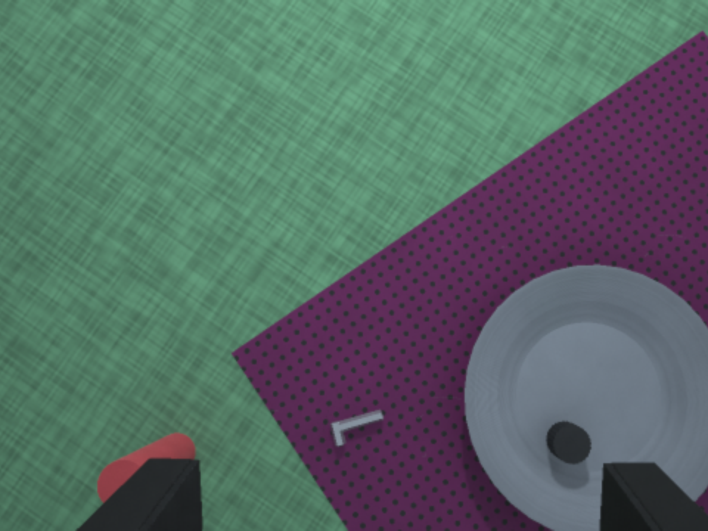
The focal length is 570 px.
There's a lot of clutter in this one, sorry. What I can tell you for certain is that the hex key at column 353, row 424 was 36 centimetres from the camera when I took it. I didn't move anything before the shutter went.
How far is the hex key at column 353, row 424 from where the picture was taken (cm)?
36 centimetres
